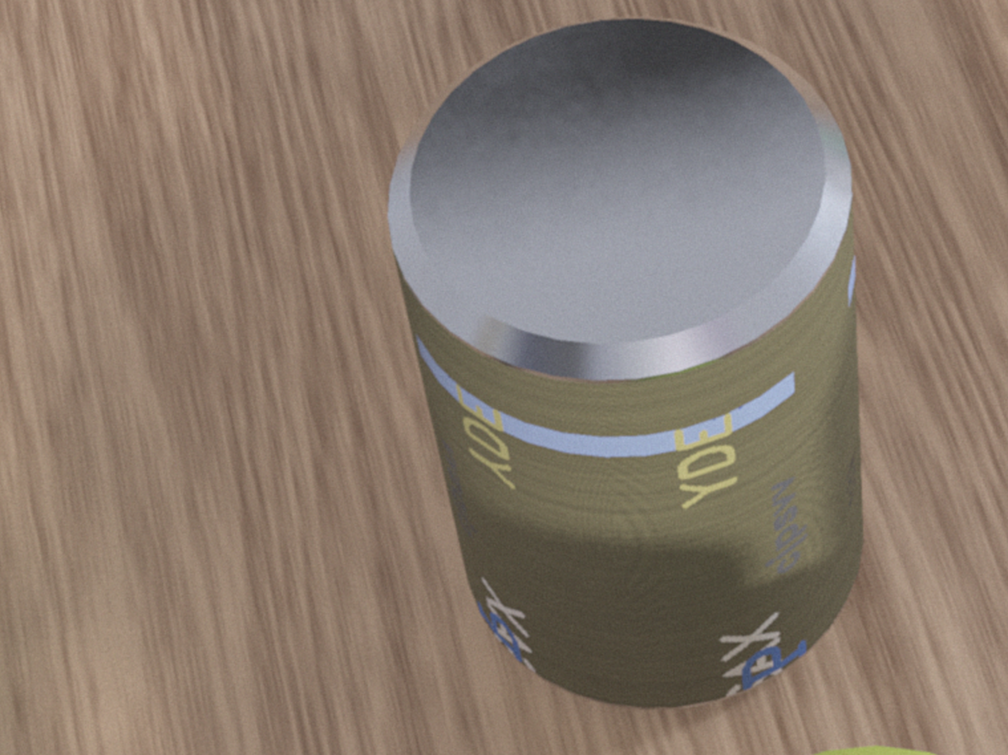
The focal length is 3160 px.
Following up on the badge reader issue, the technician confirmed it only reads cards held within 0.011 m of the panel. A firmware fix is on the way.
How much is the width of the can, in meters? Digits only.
0.072
